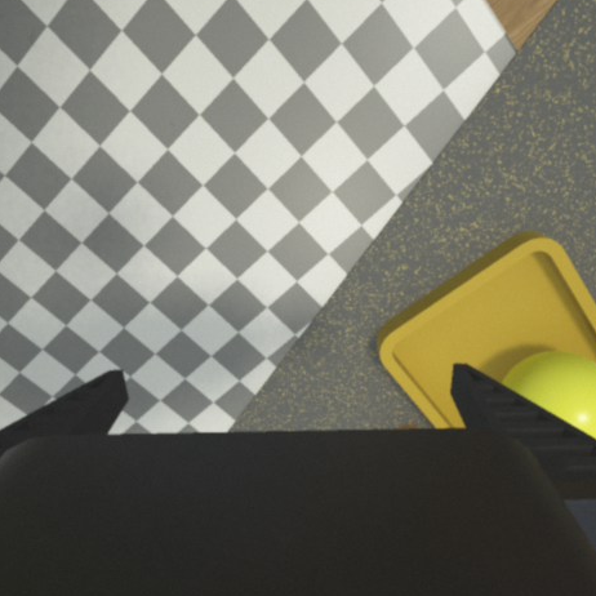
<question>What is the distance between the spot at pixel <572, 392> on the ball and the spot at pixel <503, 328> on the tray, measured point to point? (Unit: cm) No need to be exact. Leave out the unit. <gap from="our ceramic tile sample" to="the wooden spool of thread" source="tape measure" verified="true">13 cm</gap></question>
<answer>6</answer>
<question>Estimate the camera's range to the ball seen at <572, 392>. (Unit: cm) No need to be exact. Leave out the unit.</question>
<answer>24</answer>
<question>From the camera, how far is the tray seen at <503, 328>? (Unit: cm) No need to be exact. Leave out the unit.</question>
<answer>29</answer>
